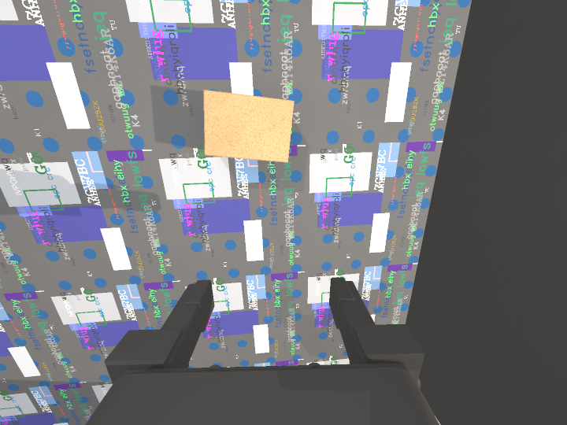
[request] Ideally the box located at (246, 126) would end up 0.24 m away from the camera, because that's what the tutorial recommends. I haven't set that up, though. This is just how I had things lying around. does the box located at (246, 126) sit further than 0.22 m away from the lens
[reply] No
